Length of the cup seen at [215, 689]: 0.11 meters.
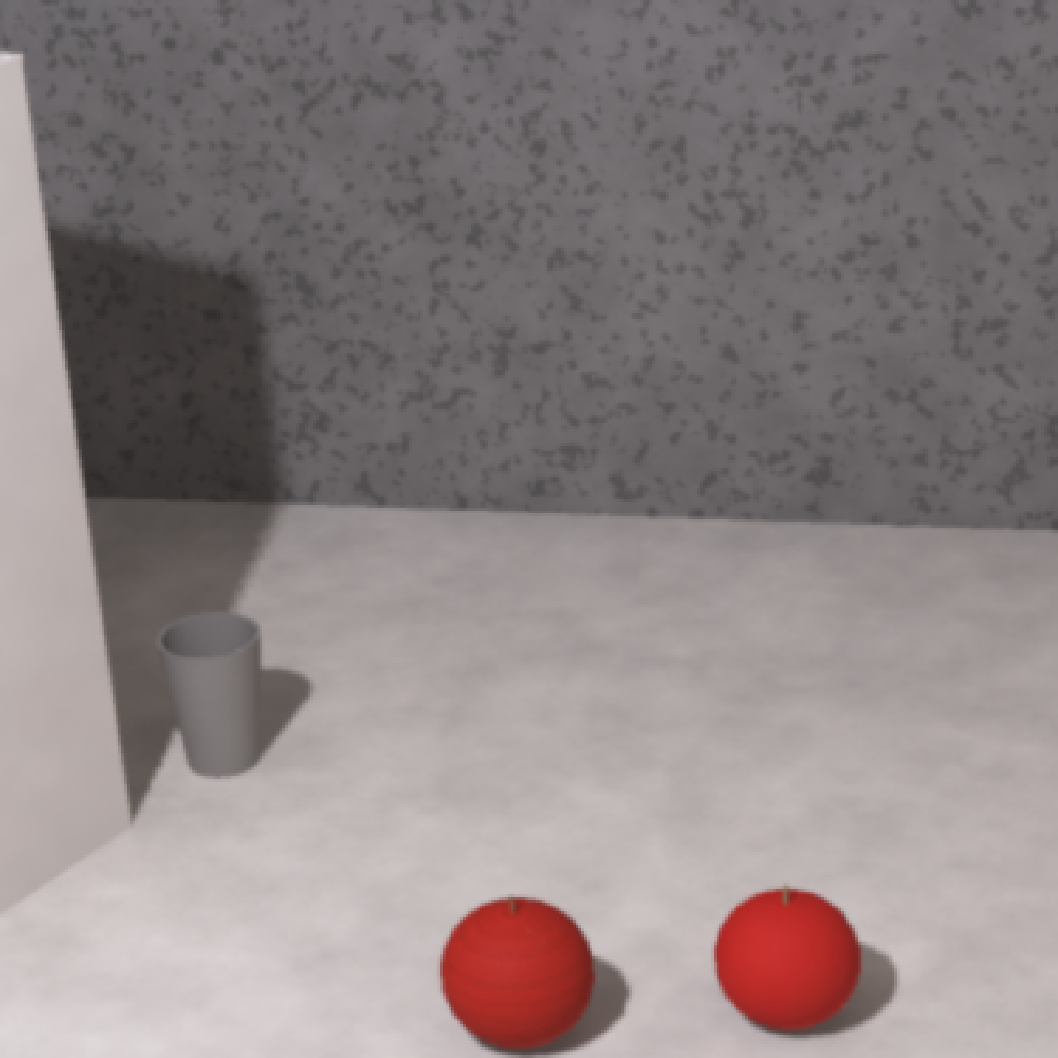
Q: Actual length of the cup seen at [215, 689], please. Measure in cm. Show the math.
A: Physical size ≈ 11.0 cm (from the question)
Answer: 11.0 cm
